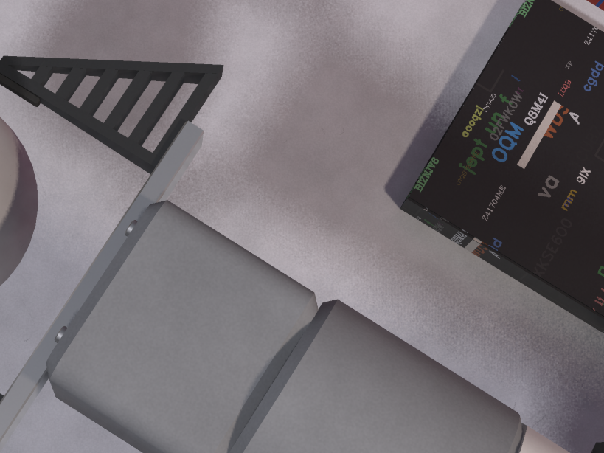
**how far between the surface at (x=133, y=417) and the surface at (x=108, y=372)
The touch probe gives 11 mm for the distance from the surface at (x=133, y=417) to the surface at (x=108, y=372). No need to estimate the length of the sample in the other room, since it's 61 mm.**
11 mm

